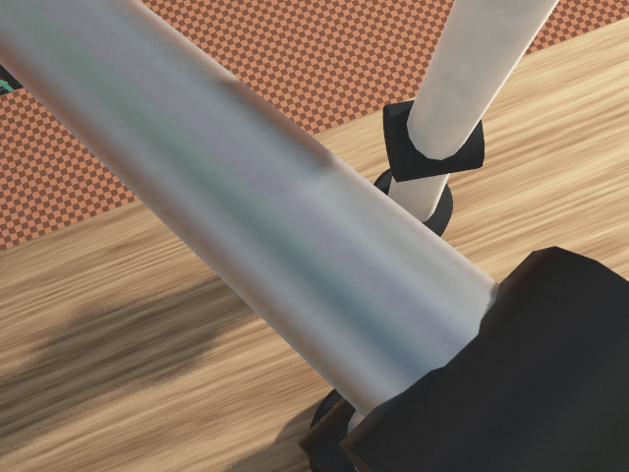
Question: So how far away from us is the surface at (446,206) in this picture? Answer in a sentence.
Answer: It's about 32.8 inches away.

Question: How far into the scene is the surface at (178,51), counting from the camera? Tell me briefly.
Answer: About 16.9 inches.

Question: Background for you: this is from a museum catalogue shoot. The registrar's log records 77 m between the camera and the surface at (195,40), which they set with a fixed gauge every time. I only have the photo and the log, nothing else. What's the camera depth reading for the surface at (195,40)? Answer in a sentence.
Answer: That 77 m doesn't fit this picture. I'd estimate 77.2 inches.

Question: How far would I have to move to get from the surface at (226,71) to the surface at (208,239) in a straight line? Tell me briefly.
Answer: Just about 3.5 inches.

